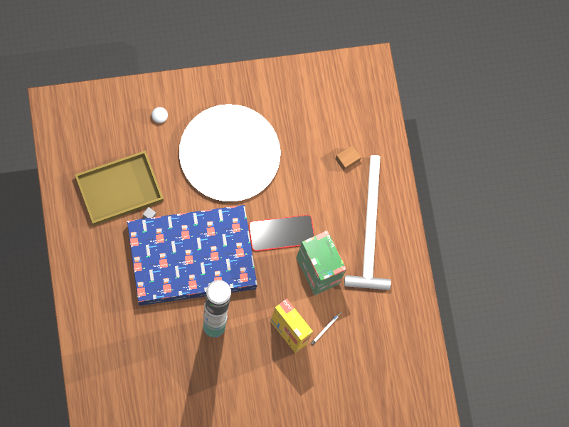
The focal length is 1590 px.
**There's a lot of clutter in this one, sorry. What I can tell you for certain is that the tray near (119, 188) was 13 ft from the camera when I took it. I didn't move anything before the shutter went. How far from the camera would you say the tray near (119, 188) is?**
13 ft.

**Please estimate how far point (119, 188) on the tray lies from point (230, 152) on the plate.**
1 ft.

